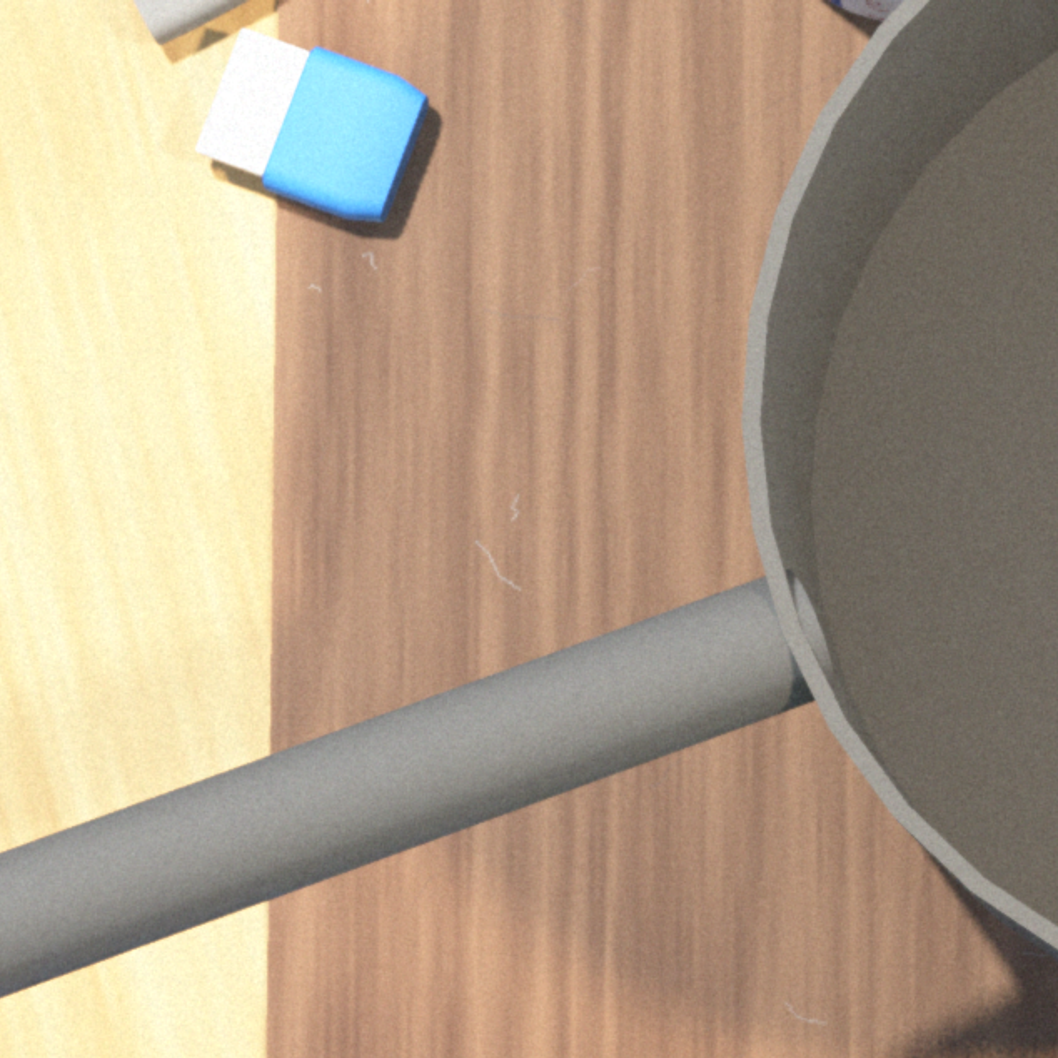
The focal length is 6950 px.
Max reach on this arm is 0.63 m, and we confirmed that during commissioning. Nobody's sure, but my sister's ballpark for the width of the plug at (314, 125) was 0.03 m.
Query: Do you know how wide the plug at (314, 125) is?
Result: 0.04 m
